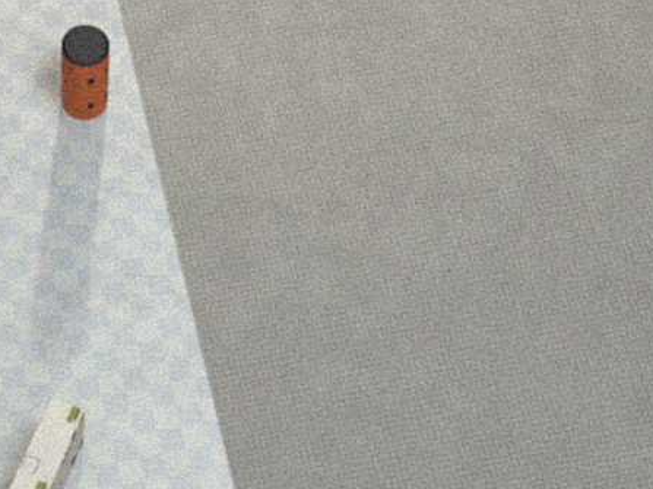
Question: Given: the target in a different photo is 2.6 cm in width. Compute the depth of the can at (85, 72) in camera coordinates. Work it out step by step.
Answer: Real span: about 5.1 cm
Edge pixels: (62, 72), (108, 72)
Span in the image = 108 - 62 = 46 px
Focal length: about 2270 px
Distance from the camera = focal length * real span / span in the image = 2270 * 5.1 / 46 = 251.7 cm
